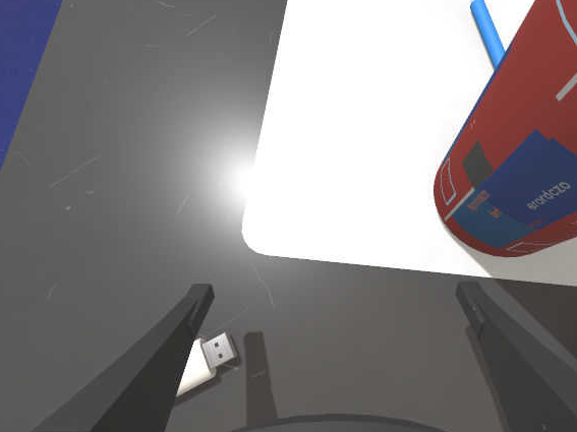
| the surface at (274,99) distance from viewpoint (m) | 0.199 |
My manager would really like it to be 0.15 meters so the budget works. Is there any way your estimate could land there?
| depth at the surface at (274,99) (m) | 0.199 |
